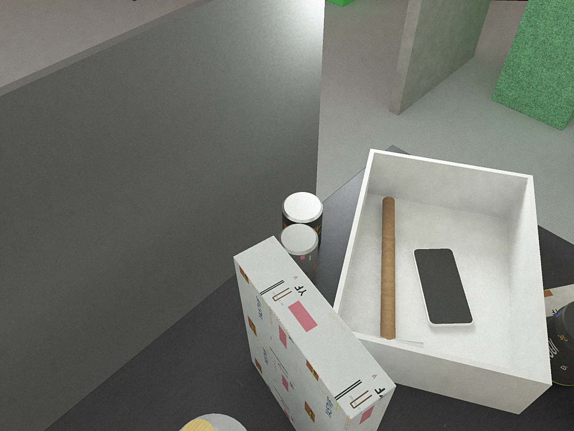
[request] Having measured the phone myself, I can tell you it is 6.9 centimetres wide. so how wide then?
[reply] 6.9 centimetres
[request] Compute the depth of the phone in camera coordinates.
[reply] 72.9 centimetres
